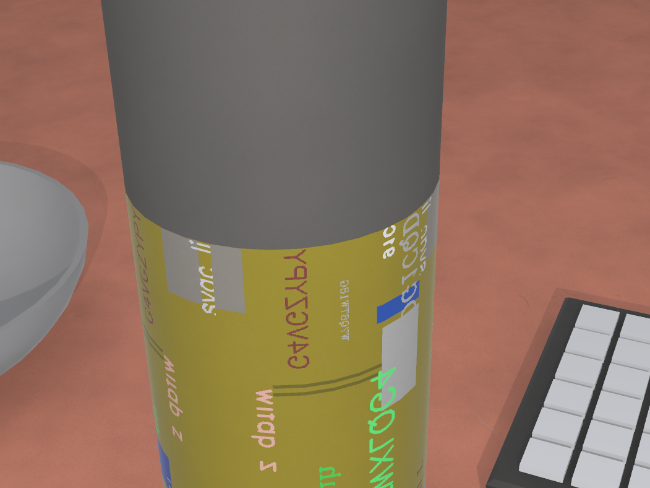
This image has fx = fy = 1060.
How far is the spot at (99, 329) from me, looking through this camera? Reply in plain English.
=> It's roughly 496 millimeters from the lens.
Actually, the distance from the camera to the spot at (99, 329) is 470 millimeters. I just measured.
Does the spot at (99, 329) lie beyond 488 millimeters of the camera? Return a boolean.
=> false
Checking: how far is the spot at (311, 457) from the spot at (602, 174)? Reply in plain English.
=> It comes to 355 millimeters.
